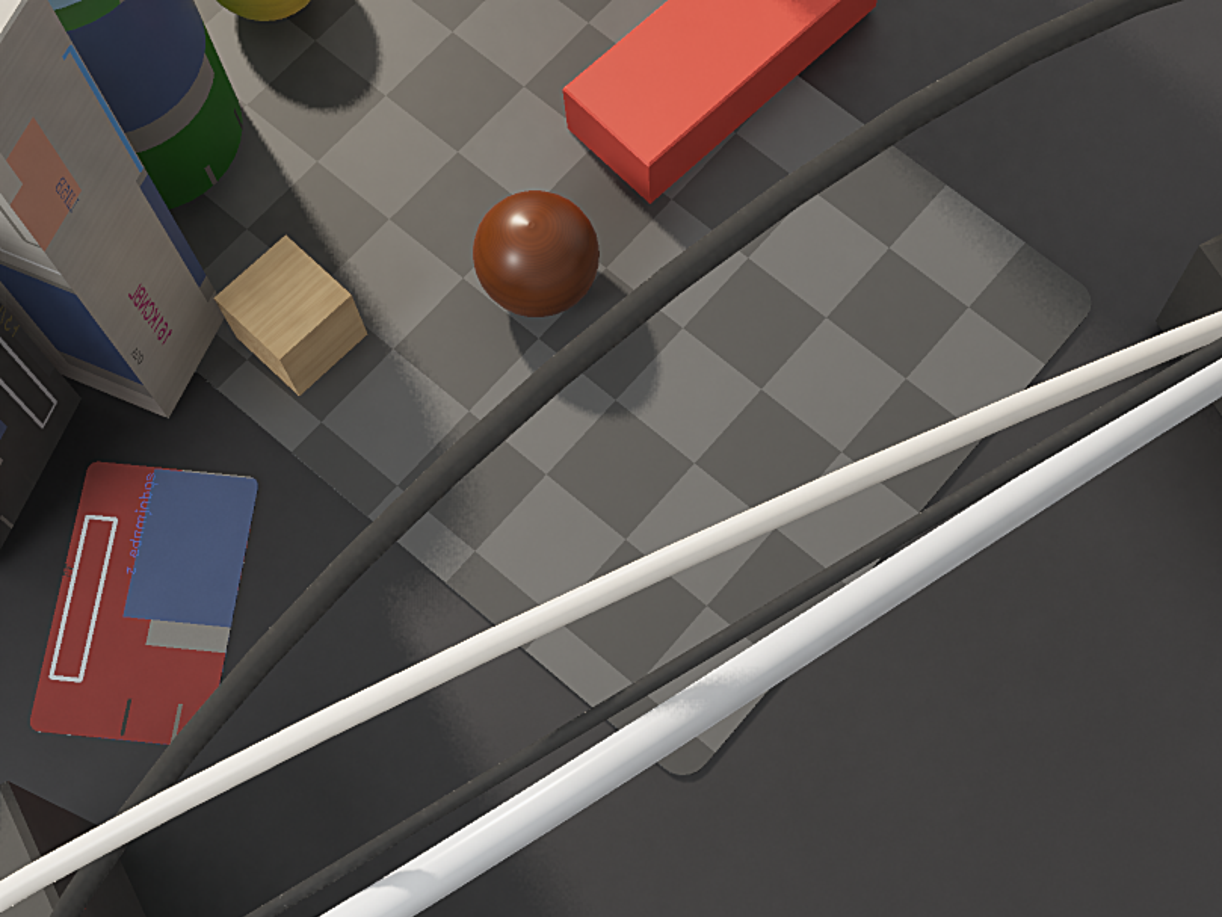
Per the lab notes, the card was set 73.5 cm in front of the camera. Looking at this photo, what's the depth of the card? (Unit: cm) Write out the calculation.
Distance ≈ 73.5 cm (given)
No estimate is needed, so the answer is 73.5 cm.
